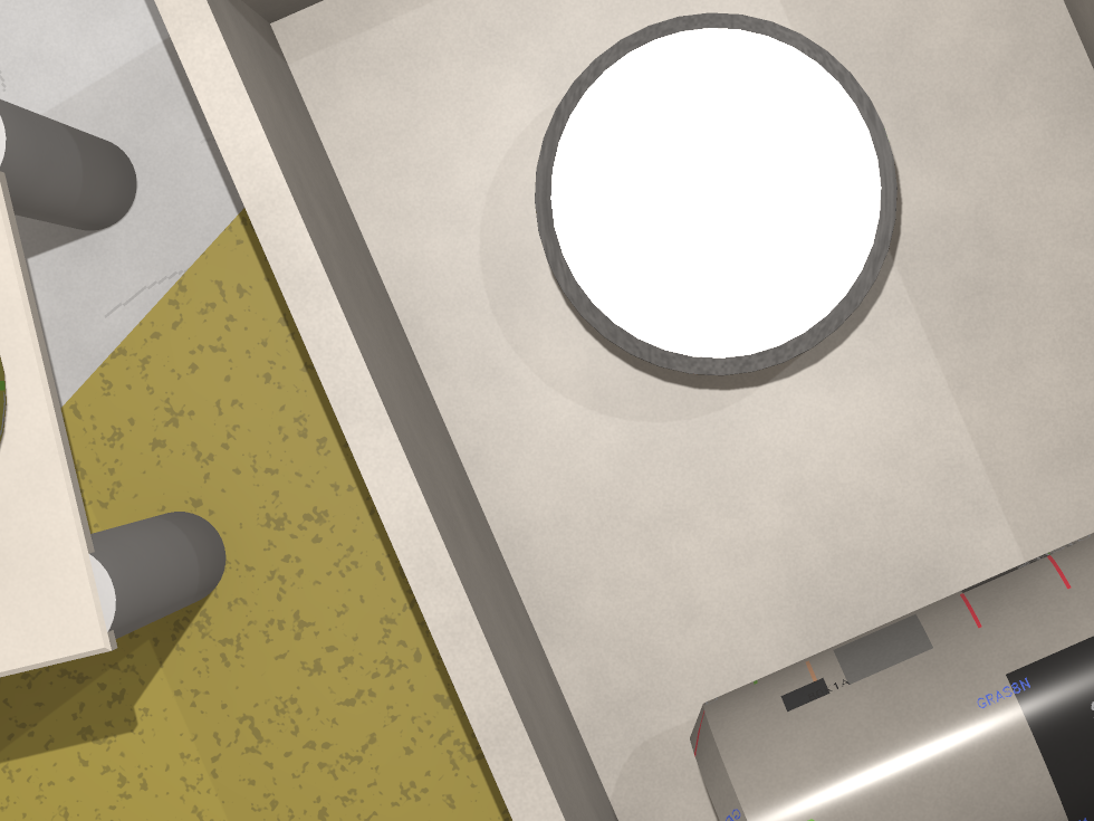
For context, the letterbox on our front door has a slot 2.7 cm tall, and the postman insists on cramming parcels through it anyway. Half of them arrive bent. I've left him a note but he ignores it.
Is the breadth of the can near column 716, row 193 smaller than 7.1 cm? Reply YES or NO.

NO

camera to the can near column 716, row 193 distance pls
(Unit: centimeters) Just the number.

68.5

